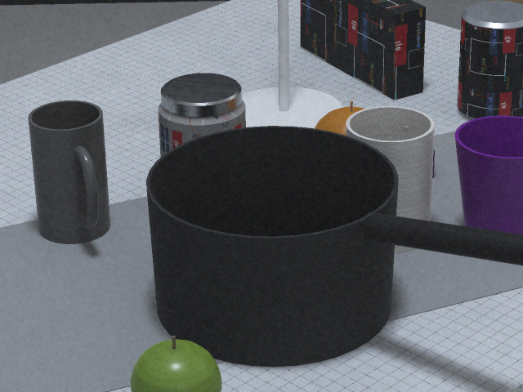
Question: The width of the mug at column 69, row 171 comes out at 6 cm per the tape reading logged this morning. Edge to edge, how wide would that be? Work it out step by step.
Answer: Actual size ≈ 6.0 cm (given)
So the width is 6.0 cm.
